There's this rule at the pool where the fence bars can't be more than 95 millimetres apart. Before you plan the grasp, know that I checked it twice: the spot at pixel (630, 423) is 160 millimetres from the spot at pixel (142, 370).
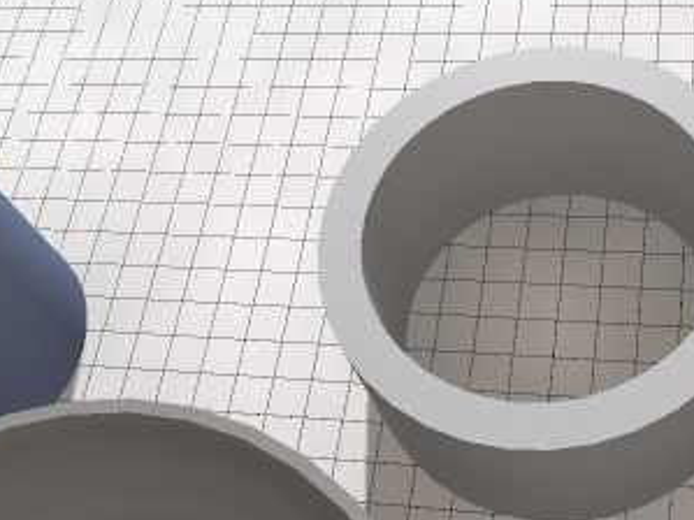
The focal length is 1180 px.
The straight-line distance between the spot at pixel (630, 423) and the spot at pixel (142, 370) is 160 millimetres.
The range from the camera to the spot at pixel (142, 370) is 358 millimetres.
